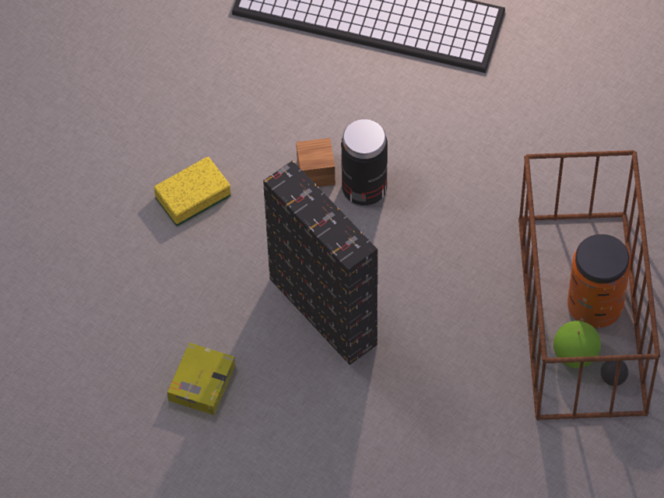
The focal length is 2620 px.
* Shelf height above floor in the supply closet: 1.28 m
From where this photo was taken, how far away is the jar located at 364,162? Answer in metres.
approx. 4.05 m

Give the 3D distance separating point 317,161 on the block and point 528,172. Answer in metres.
approx. 0.37 m

